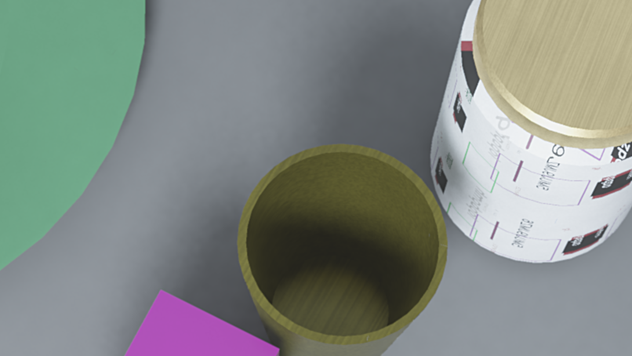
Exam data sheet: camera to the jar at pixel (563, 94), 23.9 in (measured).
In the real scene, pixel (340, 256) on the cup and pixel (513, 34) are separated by 4.9 in, point to point.
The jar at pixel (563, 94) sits 23.9 in from the camera.
